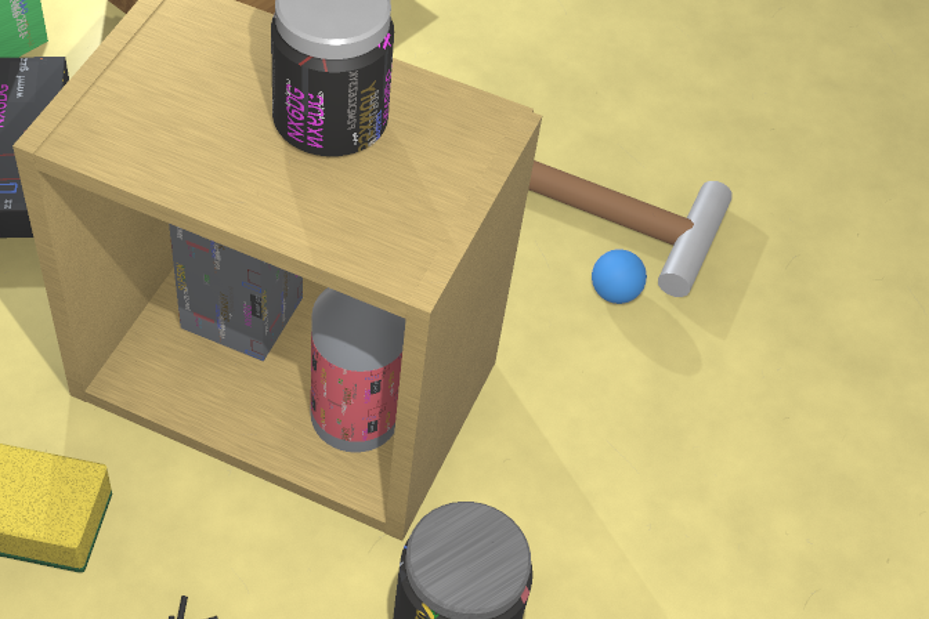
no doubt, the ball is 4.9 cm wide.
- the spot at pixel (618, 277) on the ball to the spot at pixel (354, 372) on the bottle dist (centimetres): 31.3
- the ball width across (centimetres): 4.9
